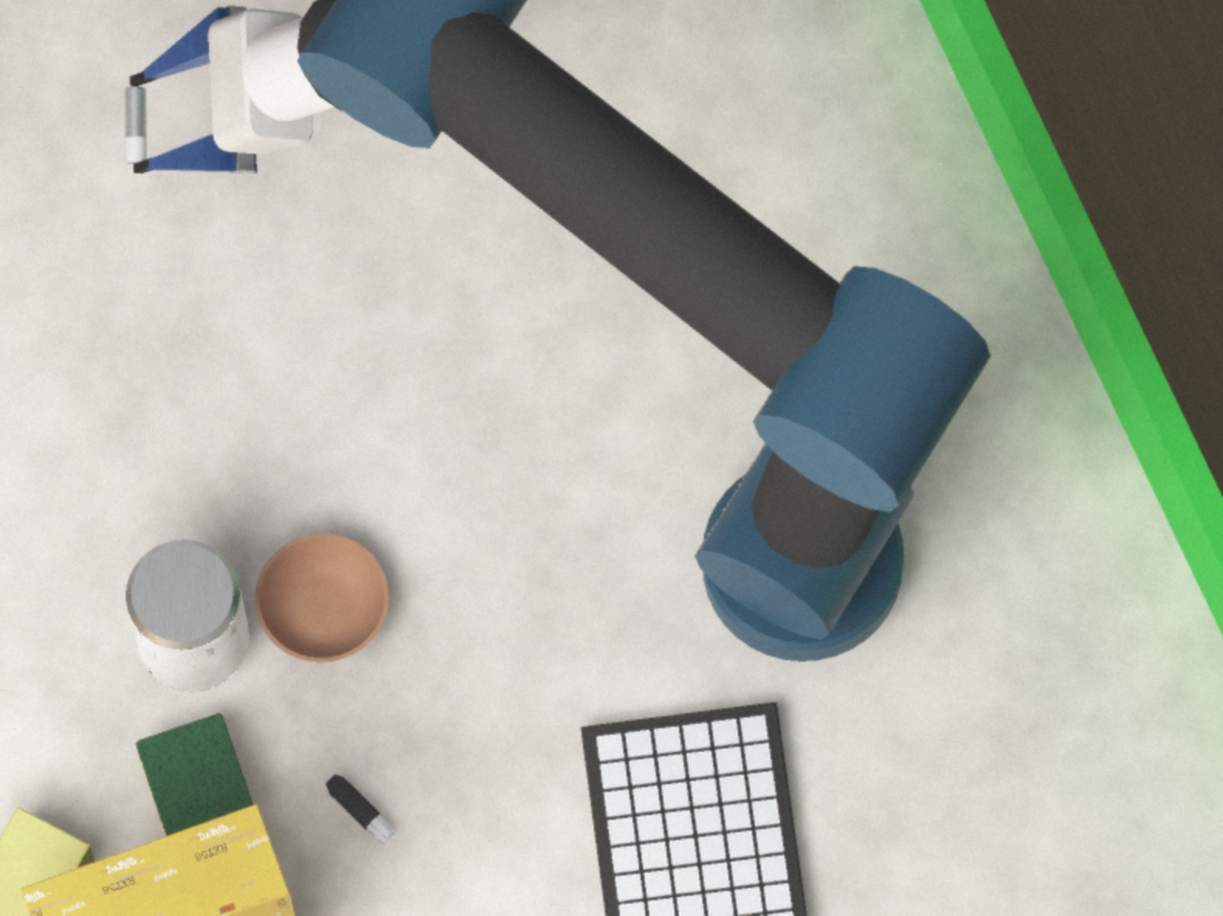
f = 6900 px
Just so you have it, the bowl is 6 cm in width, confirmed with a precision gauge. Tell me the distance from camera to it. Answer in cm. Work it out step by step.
Actual size ≈ 6.0 cm (from the question)
Edges: (275, 644), (368, 551)
Size in pixels = sqrt((368 - 275)^2 + (644 - 551)^2) = 132 px
Distance = focal length * actual size / size in pixels = 6900 * 6.0 / 132 = 313.6 cm
